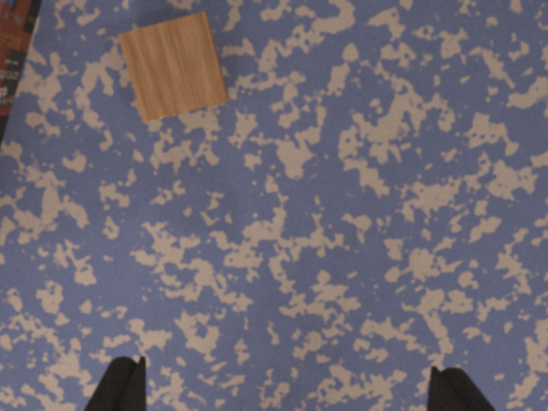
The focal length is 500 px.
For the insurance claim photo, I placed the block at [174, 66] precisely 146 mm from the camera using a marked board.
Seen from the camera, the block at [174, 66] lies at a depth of 146 mm.
